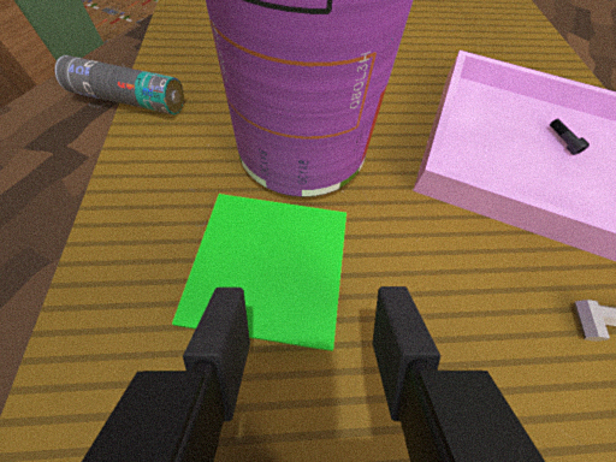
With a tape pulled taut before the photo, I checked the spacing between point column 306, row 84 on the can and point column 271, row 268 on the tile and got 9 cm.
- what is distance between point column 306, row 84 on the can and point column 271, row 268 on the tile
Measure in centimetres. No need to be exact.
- 9 cm
